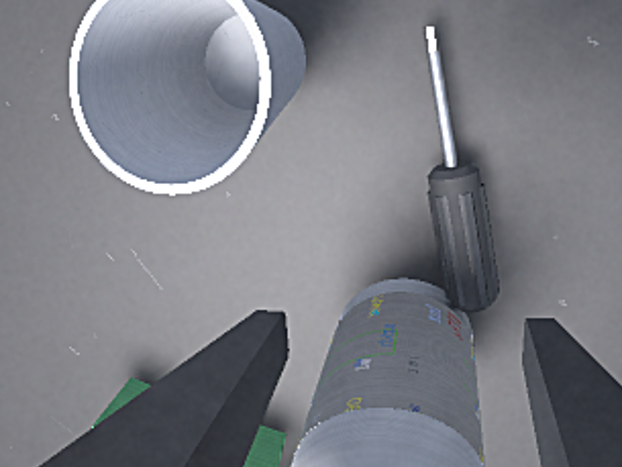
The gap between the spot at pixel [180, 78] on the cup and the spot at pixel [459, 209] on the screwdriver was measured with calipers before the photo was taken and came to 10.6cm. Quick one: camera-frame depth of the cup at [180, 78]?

That's 20.8cm.

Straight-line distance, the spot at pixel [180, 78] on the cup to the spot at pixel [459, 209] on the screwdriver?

Using the given value, 10.6cm.

